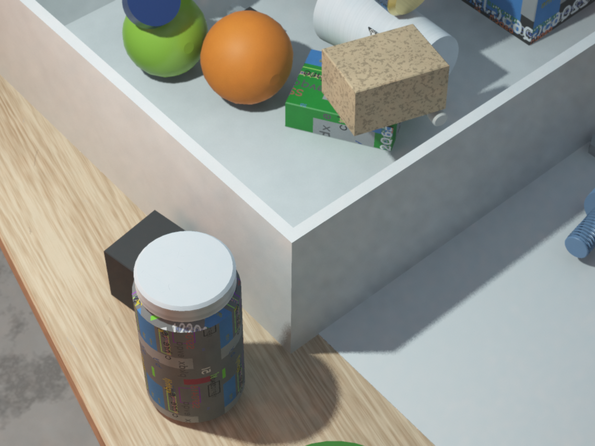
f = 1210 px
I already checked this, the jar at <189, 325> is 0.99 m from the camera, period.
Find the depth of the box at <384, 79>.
The depth is 1.165 m.

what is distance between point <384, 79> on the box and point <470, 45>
I get 0.312 m.

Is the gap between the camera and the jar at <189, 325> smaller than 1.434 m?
Yes

